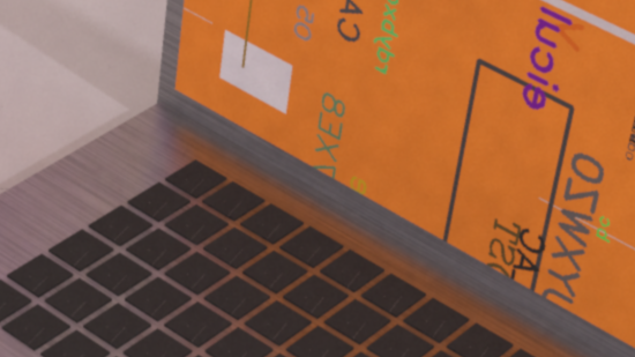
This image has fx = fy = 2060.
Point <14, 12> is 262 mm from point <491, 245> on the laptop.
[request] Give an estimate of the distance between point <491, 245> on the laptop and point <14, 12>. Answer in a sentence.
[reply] It comes to 262 mm.
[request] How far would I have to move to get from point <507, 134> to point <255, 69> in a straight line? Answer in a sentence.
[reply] It comes to 114 mm.
